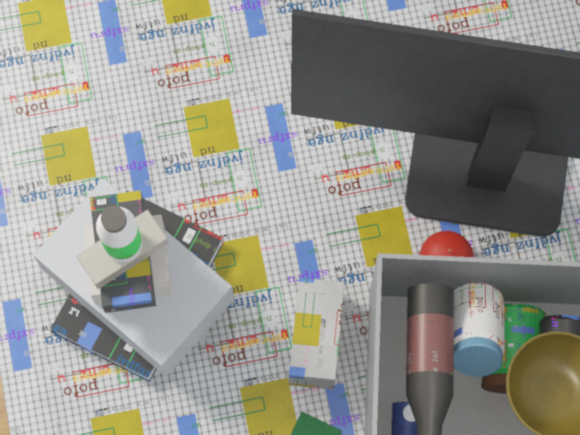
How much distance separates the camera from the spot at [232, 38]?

Approximately 2.34 meters.

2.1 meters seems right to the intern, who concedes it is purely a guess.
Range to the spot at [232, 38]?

Estimated at 2.34 meters.

